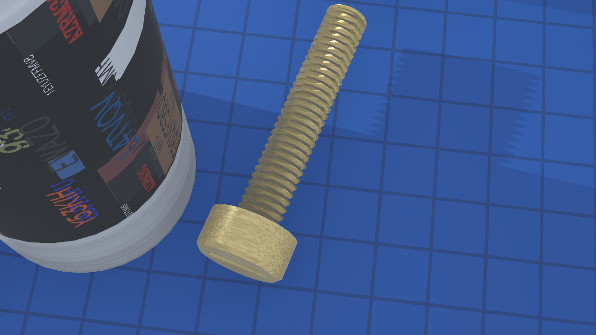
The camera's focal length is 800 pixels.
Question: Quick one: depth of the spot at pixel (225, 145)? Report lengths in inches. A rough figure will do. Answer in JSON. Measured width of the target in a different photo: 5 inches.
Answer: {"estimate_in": 11}

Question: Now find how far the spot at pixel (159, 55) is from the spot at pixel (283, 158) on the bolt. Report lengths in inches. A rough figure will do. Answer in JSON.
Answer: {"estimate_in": 3}

